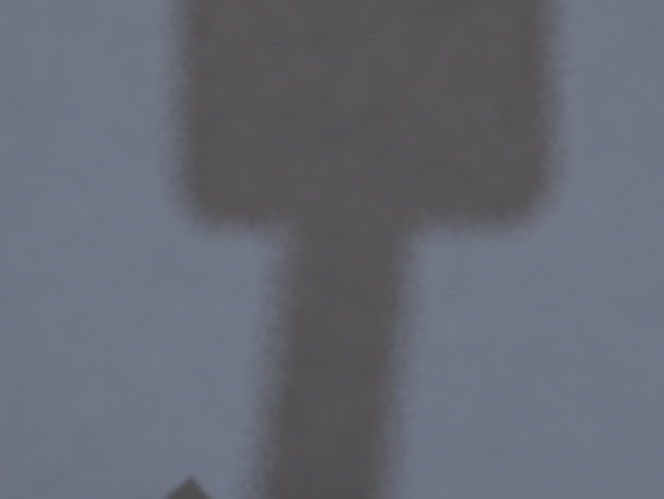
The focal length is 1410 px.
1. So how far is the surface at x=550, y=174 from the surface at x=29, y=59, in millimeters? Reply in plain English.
The vector from the surface at x=550, y=174 to the surface at x=29, y=59 has a length of 79 mm.
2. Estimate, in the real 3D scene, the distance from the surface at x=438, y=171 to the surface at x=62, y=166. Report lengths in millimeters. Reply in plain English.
The distance from the surface at x=438, y=171 to the surface at x=62, y=166 is 55 mm.
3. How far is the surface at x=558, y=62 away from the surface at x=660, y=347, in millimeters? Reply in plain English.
The Euclidean distance from the surface at x=558, y=62 to the surface at x=660, y=347 measures 45 mm.
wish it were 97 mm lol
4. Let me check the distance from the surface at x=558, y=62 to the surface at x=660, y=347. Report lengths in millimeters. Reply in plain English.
Straight-line distance, the surface at x=558, y=62 to the surface at x=660, y=347: 45 mm.
